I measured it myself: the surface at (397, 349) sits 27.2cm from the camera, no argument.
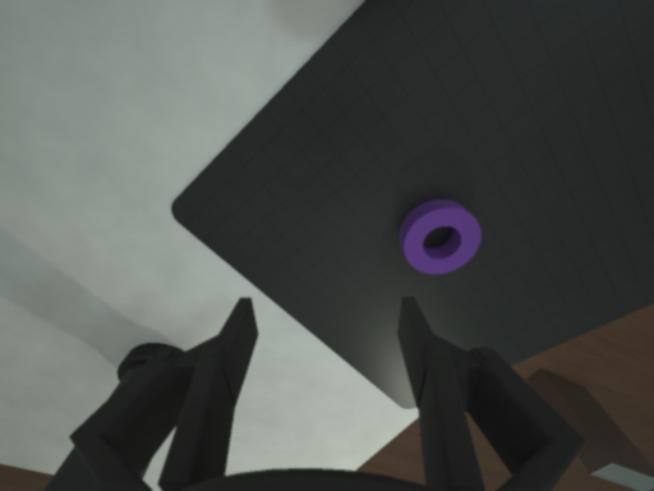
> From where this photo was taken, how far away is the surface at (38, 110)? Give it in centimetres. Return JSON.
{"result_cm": 17.4}
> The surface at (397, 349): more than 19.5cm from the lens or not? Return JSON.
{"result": true}
